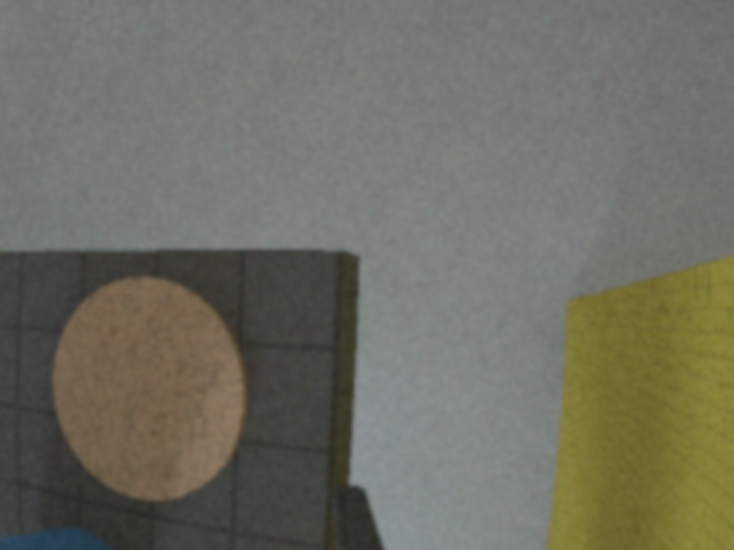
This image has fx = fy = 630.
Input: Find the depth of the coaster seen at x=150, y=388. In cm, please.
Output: 23.2 cm
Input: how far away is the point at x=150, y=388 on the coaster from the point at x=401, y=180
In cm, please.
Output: 91.7 cm
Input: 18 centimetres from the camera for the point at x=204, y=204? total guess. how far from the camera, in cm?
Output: 119 cm
